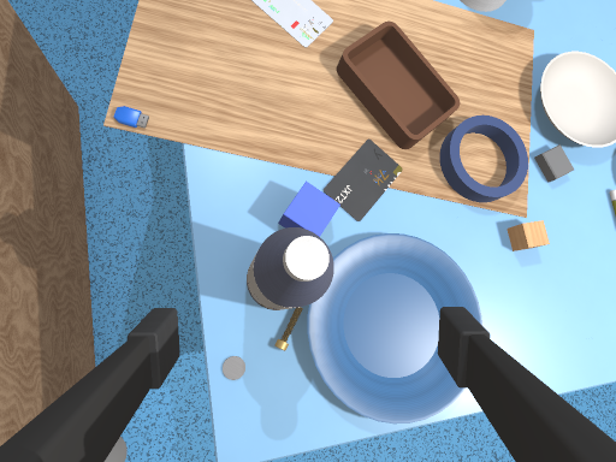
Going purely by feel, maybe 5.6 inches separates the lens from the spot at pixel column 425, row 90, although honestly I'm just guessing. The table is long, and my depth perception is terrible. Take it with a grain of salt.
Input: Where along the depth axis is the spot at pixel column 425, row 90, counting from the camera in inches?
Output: 20.7 inches
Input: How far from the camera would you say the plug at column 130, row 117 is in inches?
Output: 17.6 inches
